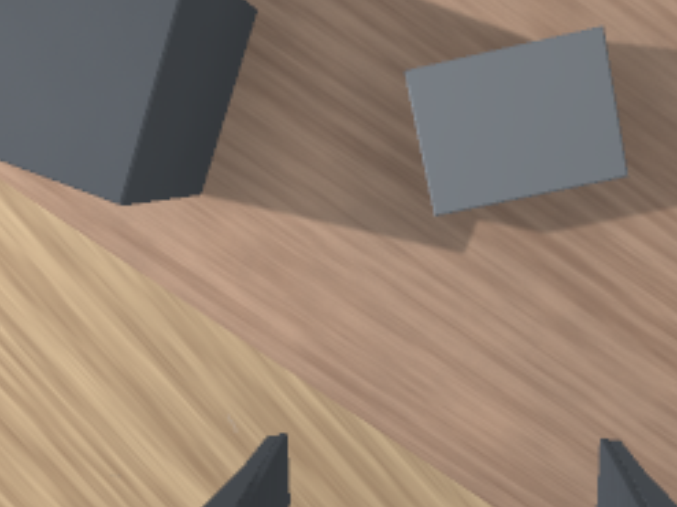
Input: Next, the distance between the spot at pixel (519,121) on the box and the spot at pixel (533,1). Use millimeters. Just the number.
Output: 57
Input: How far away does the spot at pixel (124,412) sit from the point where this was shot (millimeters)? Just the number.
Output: 299
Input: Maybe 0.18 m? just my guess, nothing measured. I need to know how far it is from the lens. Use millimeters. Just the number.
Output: 299
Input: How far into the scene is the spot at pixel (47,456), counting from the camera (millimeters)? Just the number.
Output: 310
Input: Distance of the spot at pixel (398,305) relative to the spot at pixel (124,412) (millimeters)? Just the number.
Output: 140
